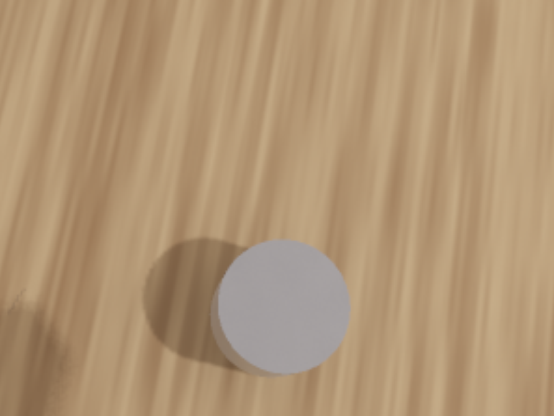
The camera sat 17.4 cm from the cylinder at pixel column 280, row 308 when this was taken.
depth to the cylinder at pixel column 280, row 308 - 17.4 cm.
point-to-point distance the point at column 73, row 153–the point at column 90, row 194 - 1 cm.
